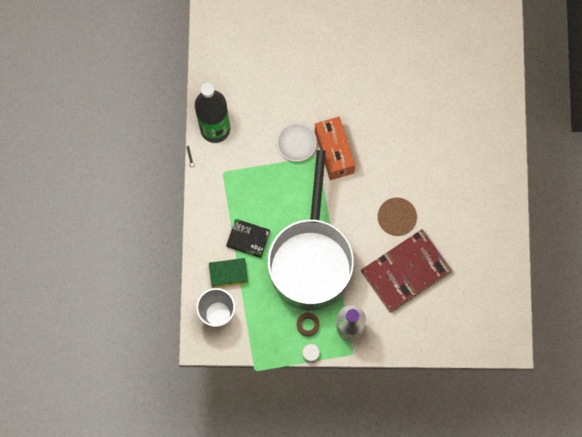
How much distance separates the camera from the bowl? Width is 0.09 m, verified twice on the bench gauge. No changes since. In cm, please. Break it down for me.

Actual span ≈ 9.0 cm (from the question)
Edges: (277, 142), (316, 142)
Apparent span = 316 − 277 = 39 px
Focal length ≈ 1380 px
Depth = focal length × actual span / apparent span = 1380 × 9.0 / 39 = 318.5 cm
